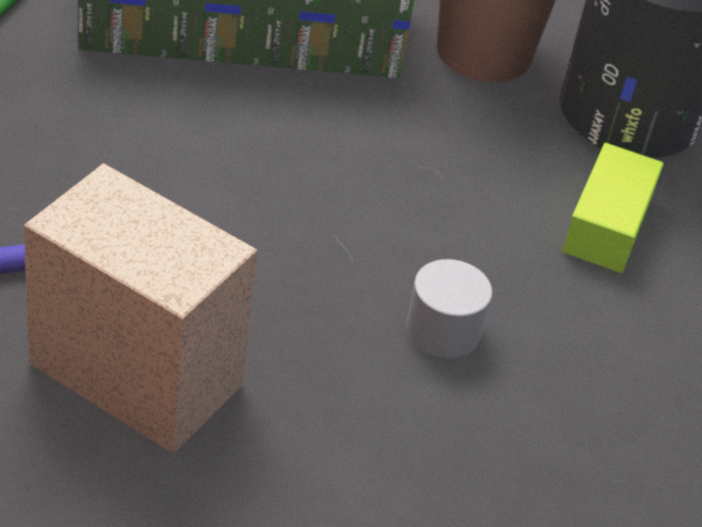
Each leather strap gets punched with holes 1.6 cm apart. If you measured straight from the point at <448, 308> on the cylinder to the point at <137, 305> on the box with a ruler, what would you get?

Approximately 15.8 cm

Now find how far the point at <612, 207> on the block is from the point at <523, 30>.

Approximately 13.3 cm

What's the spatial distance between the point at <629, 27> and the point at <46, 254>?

Approximately 32.9 cm

